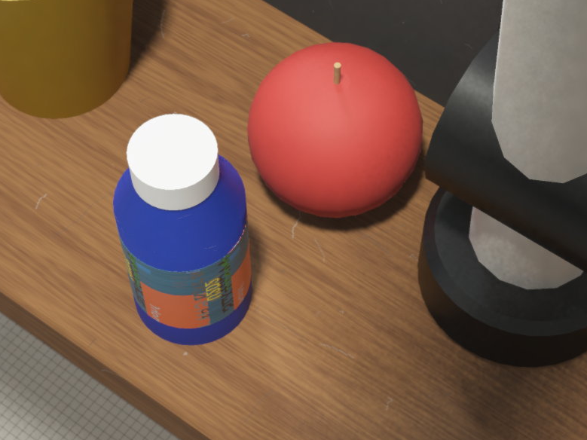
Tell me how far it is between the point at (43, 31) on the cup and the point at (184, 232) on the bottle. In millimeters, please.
110
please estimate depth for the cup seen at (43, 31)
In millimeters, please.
511
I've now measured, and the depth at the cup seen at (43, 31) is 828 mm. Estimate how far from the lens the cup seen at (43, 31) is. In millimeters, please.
828
